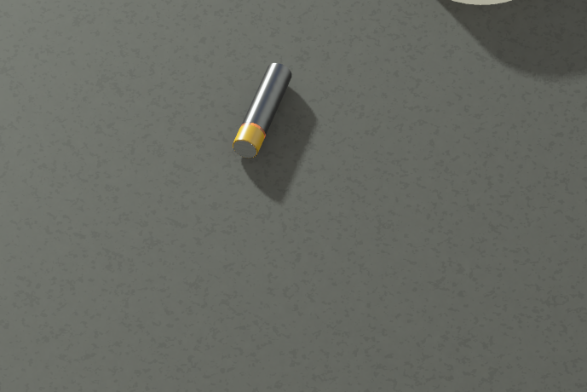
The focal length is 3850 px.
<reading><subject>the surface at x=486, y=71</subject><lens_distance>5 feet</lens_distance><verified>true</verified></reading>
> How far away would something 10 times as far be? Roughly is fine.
Going by the figure you gave, it's 50 feet.
